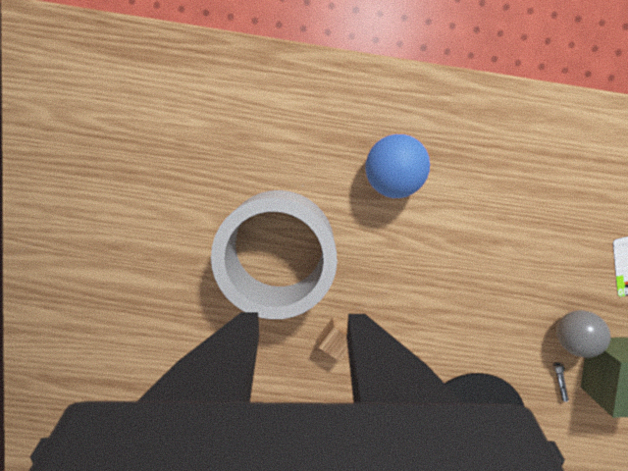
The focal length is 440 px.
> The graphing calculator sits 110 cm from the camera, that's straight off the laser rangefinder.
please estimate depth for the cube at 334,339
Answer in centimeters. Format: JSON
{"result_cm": 37.4}
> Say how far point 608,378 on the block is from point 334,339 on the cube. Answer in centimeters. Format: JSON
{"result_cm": 23.5}
